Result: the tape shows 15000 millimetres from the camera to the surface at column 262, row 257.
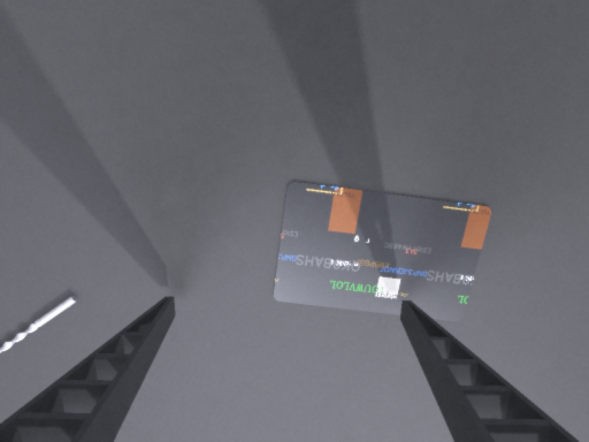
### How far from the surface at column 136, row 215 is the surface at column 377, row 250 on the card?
Close to 103 millimetres.

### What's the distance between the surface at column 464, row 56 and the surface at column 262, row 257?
Roughly 112 millimetres.

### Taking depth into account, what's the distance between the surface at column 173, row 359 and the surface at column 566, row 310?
Somewhere around 181 millimetres.

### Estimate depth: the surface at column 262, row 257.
That 15000 millimetres doesn't fit this picture. I'd estimate 171 millimetres.

